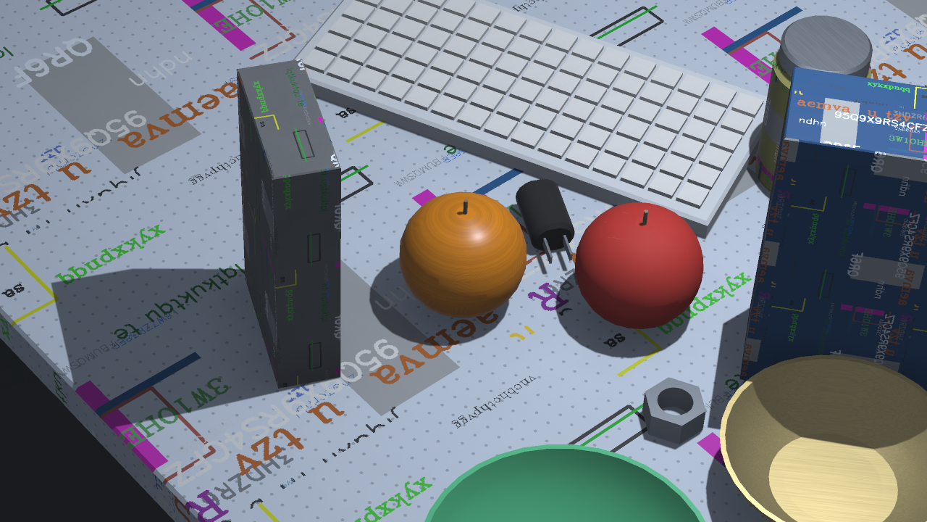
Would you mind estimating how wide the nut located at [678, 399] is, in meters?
Around 0.04 metres
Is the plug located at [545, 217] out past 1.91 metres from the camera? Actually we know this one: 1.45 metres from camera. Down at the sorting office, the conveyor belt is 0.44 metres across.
No
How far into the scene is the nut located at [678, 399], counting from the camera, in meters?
Around 1.37 metres
